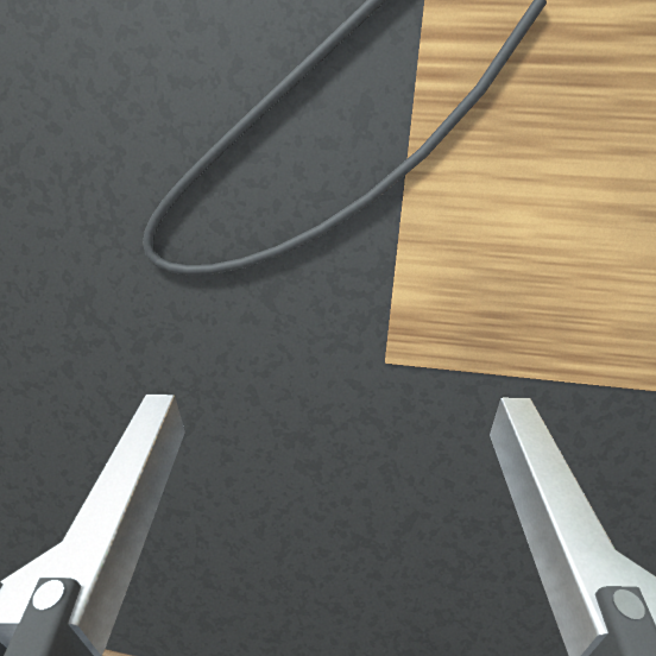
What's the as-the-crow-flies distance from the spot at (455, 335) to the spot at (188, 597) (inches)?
9.5
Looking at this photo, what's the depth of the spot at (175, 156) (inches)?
8.4
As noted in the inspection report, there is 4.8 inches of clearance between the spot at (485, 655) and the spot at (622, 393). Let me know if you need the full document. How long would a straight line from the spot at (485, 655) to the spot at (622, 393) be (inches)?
4.8
